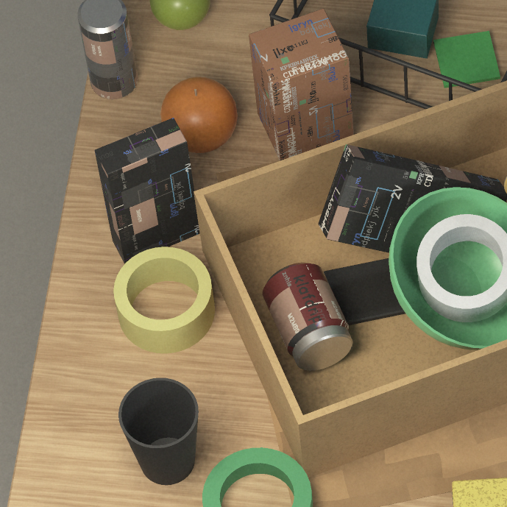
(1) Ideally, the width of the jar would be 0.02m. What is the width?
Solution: 0.07m.
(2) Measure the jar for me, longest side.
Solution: 0.11m.
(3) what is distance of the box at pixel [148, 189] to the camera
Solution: 3.18m.
